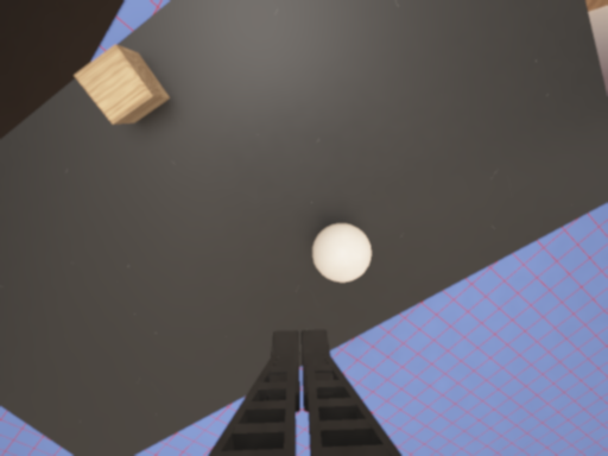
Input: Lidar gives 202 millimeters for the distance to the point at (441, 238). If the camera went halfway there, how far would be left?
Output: 101 millimeters
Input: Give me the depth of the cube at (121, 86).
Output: around 139 millimeters
